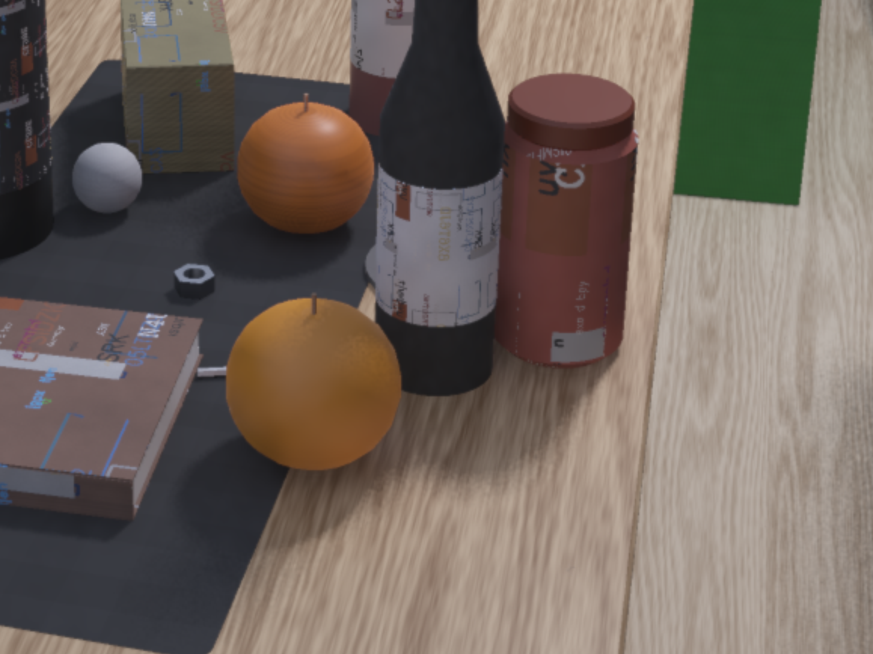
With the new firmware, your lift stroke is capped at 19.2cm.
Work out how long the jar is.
14.7cm or so.
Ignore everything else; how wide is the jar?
About 6.3cm across.
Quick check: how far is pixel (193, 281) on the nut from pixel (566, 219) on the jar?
It comes to 21.3cm.
